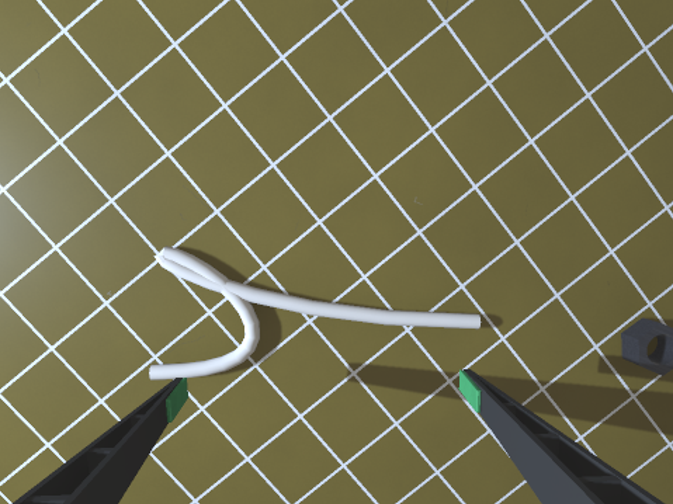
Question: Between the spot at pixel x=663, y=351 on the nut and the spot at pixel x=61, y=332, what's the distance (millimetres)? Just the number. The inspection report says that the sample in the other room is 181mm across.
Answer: 248

